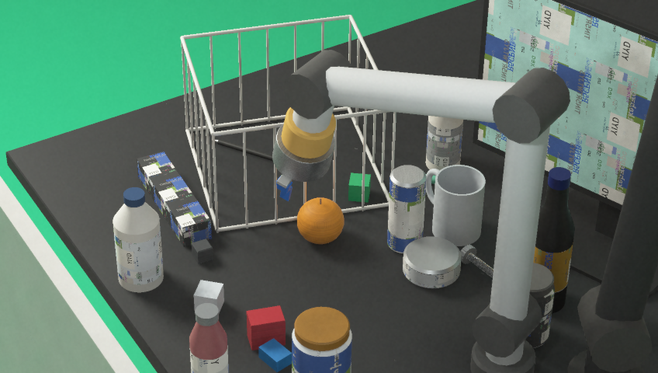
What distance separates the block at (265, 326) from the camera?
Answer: About 7.2 ft.
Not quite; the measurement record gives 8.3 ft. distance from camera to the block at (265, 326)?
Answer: 8.3 ft.
